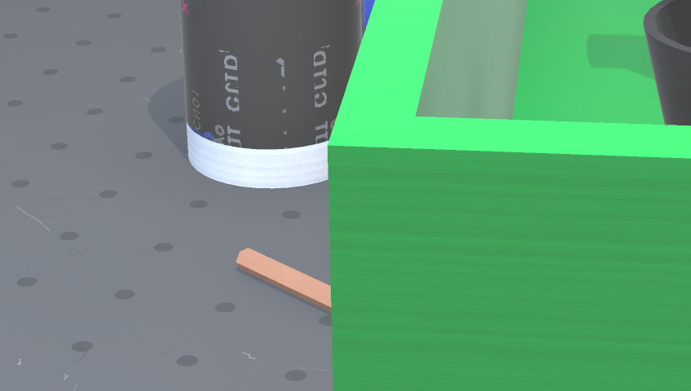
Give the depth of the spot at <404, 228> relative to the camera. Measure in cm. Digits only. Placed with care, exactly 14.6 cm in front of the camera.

14.6

